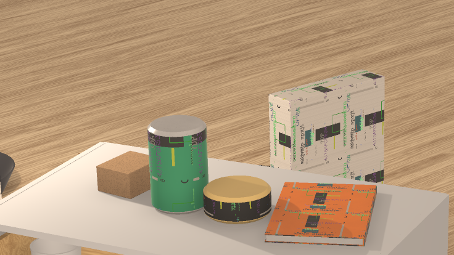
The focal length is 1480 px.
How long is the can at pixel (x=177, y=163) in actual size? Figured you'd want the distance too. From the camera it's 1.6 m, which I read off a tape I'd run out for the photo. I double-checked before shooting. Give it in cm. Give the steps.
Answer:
Depth = 160.0 cm (as stated)
Edges: (176, 115), (180, 213)
Apparent span = sqrt((180 - 176)^2 + (213 - 115)^2) = 98 px
Physical span = depth * apparent span / focal length = 160.0 * 98 / 1480 = 10.6 cm
